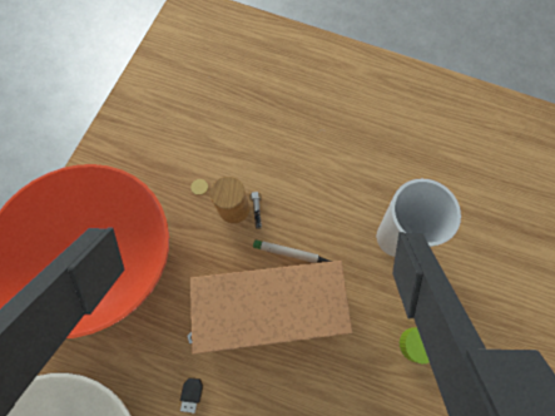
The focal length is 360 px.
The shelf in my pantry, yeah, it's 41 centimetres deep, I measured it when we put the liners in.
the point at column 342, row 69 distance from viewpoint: 50 centimetres.
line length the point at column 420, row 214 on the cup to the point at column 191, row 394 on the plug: 30 centimetres.
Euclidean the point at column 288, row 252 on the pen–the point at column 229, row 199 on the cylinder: 9 centimetres.
